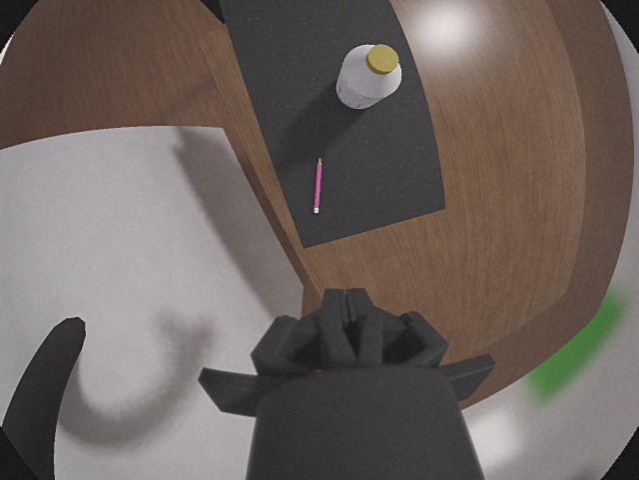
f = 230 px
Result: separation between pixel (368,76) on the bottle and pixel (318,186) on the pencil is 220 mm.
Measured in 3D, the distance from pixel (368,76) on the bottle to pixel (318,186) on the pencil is 220 mm.
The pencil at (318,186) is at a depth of 404 mm.
